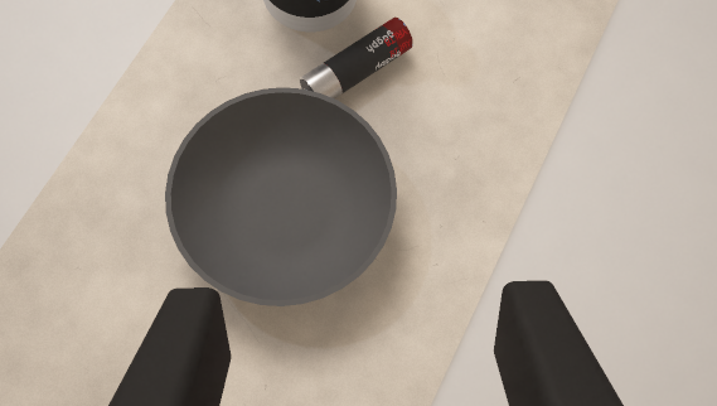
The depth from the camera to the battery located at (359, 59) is 0.353 meters.
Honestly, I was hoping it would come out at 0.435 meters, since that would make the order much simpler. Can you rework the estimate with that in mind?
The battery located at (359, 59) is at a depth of 0.353 meters.
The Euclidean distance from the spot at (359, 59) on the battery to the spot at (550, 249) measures 0.156 meters.
